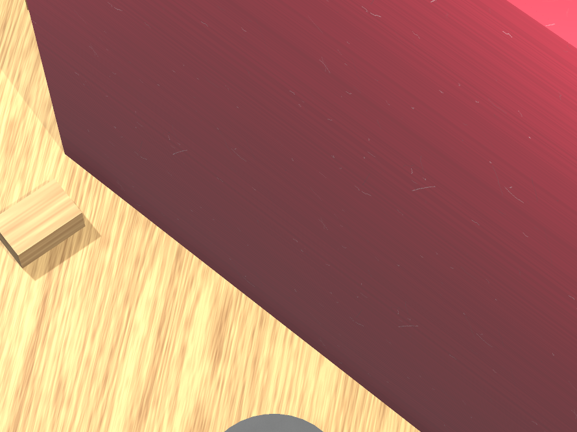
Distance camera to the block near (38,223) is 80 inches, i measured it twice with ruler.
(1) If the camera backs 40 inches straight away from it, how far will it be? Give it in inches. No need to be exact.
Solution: 120 inches
